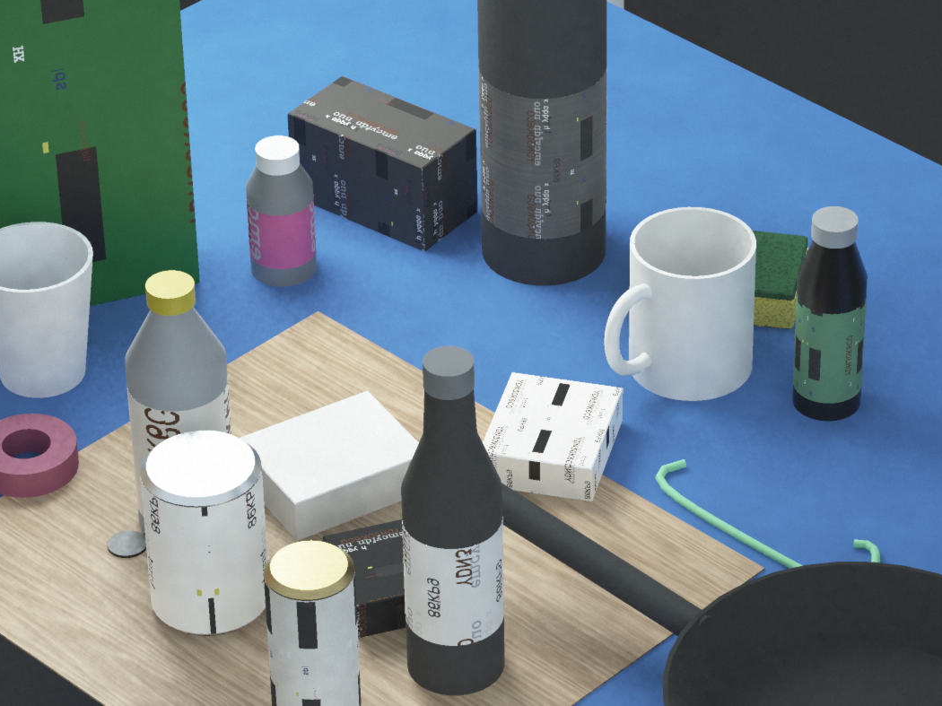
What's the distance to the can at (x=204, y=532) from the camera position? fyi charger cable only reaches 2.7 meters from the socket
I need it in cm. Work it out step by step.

Physical span ~ 7.3 cm
Edges: (146, 537), (265, 529)
Span in the image = sqrt((265 - 146)**2 + (537 - 529)**2) = 119 px
Focal length ~ 3830 px
Distance = focal length * physical span / span in the image = 3830 * 7.3 / 119 = 234.9 cm
